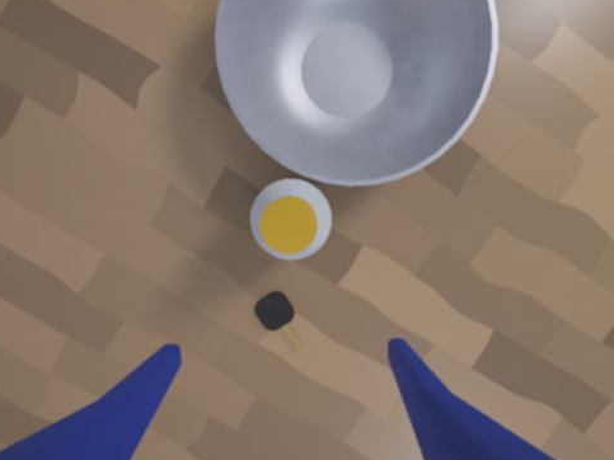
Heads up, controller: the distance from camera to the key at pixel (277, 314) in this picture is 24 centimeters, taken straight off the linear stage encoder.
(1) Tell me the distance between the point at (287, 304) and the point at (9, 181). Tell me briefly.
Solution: 18.2 centimeters
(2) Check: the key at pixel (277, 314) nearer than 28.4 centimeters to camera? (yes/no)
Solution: yes
